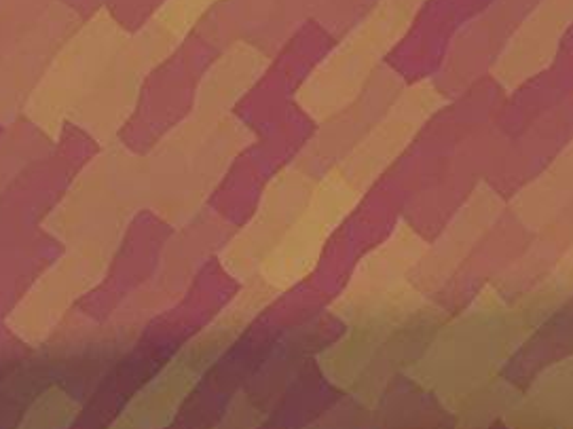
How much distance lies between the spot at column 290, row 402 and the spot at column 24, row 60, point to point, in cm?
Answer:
10.6 centimeters
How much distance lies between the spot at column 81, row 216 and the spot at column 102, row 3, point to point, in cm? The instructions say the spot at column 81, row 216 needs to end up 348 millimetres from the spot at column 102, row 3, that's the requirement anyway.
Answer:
5.1 centimeters
